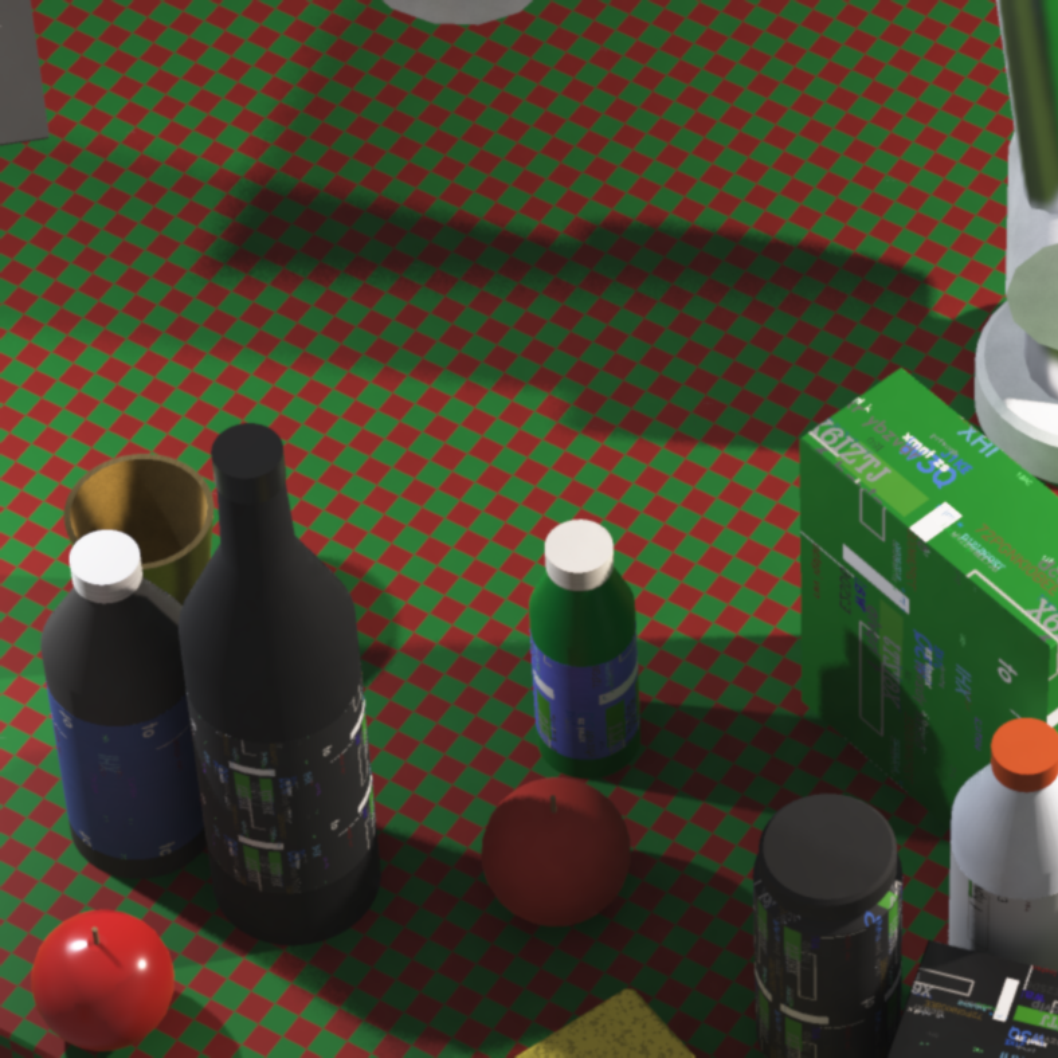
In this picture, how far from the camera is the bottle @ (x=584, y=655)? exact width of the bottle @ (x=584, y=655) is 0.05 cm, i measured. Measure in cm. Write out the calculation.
0.05 cm can't be right, so I'll go by the picture.
True span ≈ 4.7 cm
Edge pixels: (532, 651), (637, 646)
Span in the image = √((637 − 532)² + (651 − 646)²) = 105 px
Focal length ≈ 6230 px
Depth = focal length × true span / span in the image = 6230 × 4.7 / 105 = 278.9 cm
